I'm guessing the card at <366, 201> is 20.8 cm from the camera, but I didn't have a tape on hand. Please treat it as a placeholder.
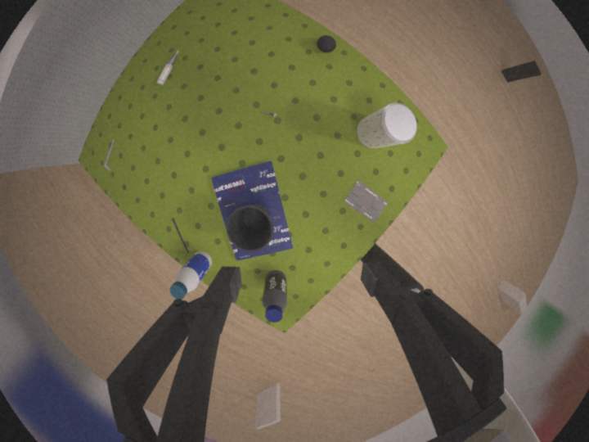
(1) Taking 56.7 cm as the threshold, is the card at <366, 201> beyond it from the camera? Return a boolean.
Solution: False
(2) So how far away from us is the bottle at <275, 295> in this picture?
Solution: Around 35.8 cm.
